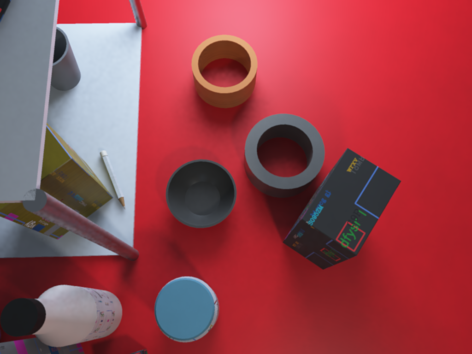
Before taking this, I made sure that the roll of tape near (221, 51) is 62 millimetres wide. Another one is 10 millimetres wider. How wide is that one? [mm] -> 72 millimetres
